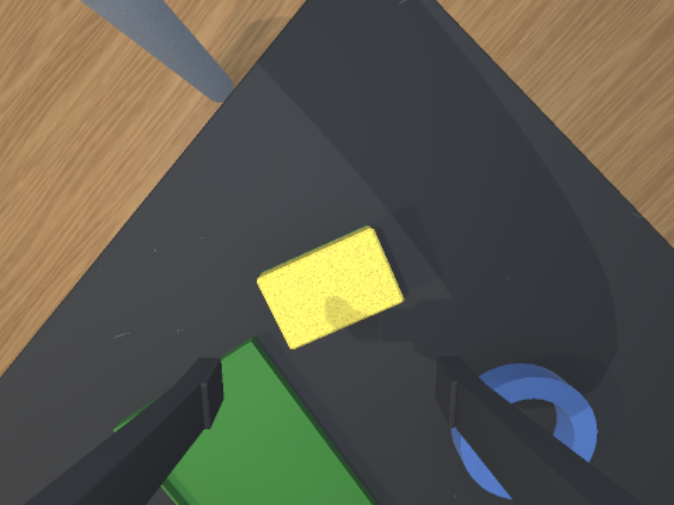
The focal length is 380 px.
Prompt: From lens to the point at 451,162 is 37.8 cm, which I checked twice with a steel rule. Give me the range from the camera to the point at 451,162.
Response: 37.8 cm.

